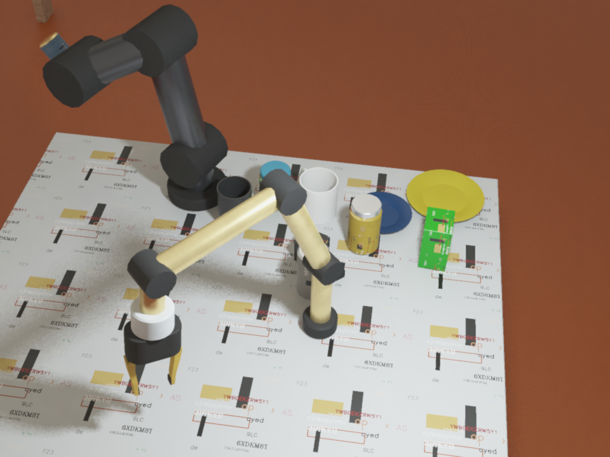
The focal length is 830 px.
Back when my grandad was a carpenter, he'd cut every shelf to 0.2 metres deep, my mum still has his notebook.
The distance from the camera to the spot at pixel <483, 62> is 3.8 metres.
